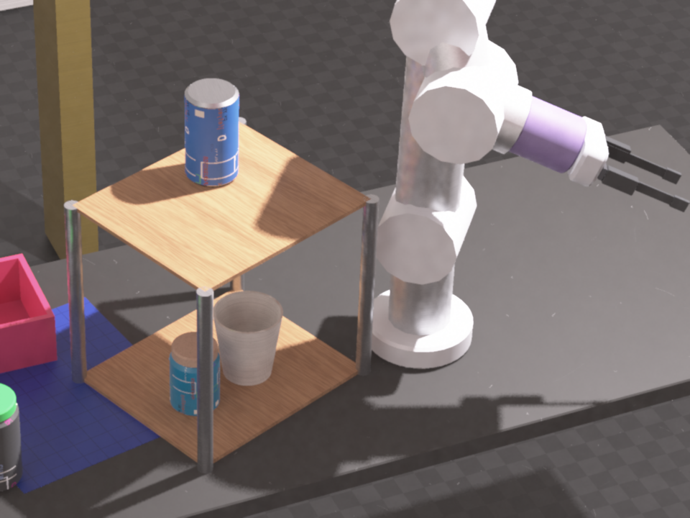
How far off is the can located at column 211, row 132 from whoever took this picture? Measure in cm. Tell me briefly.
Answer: The can located at column 211, row 132 is at a depth of 283 cm.
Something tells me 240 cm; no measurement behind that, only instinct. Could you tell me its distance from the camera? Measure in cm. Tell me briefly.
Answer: The z-distance from the camera to the can located at column 211, row 132 is 283 cm.
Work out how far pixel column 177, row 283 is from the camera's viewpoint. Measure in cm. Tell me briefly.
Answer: The distance from the camera to pixel column 177, row 283 is 317 cm.
